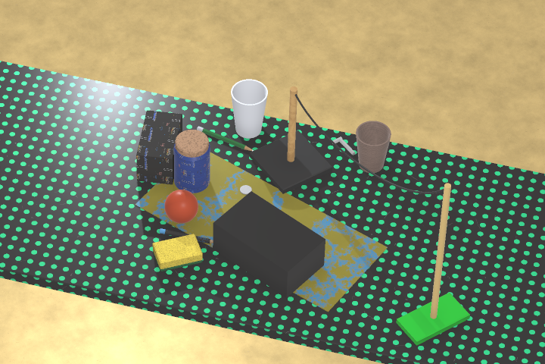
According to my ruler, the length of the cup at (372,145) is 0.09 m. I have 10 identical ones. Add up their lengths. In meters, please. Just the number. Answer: 0.9
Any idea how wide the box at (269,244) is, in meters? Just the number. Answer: 0.13
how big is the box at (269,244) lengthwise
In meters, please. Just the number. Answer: 0.2
